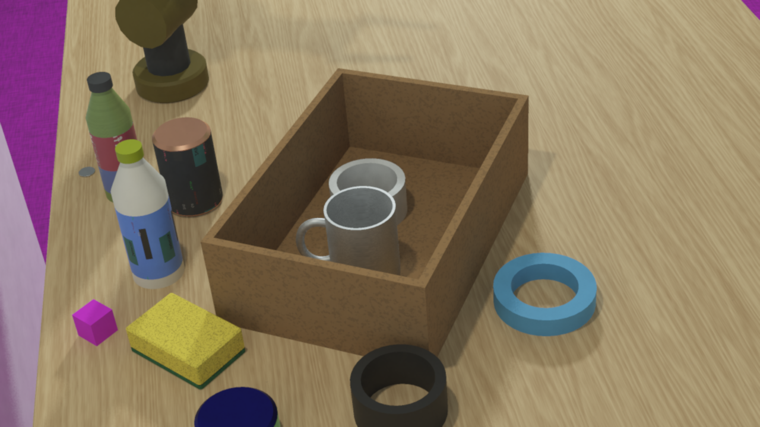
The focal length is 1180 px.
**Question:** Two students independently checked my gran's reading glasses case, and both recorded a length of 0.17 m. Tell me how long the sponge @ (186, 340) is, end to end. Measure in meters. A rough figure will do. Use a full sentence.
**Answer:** The span of the sponge @ (186, 340) along its longest direction is 0.1 m.

